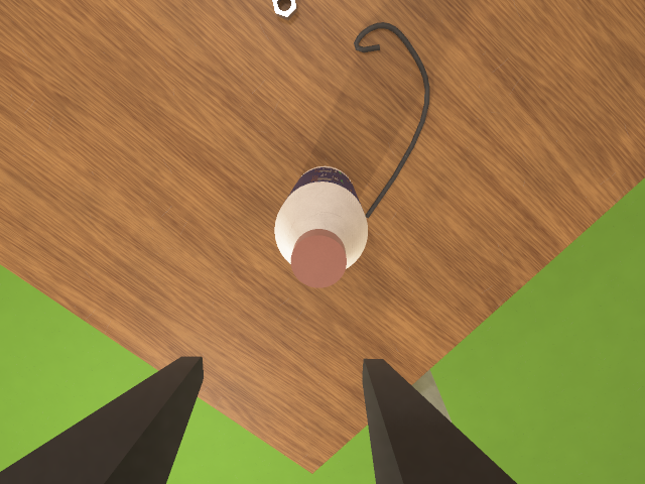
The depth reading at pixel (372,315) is 42cm.
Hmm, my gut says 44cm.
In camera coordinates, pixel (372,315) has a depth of 42cm.
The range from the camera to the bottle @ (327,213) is 22cm.
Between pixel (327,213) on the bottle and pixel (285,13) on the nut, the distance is 21cm.
